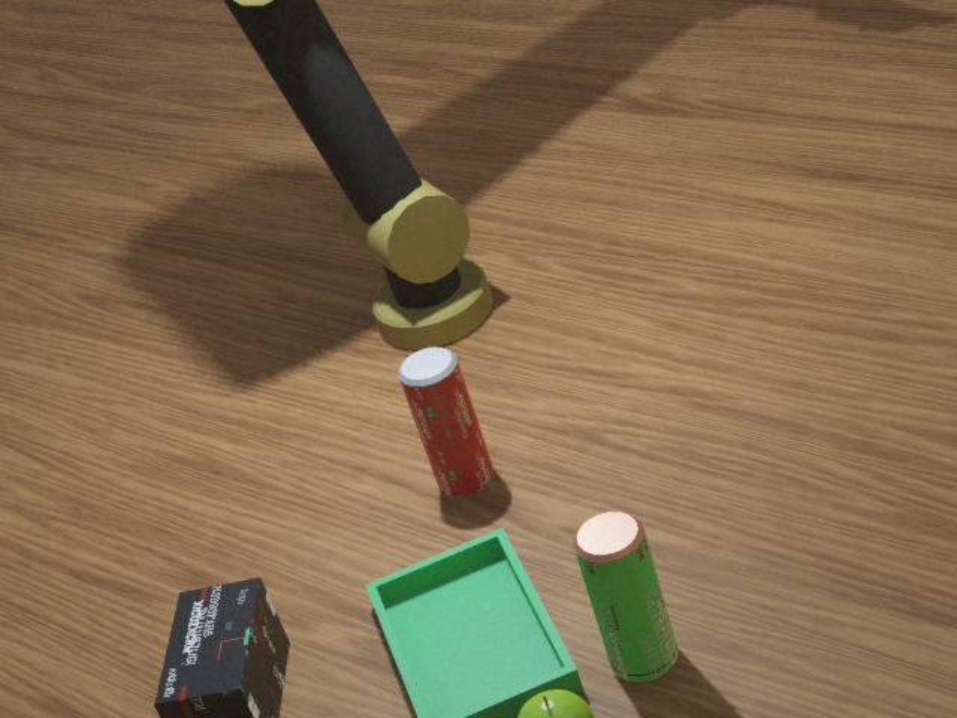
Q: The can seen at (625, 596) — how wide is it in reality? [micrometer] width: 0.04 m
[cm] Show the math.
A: Actual size: about 4.0 cm (given)
Answer: 4.0 cm
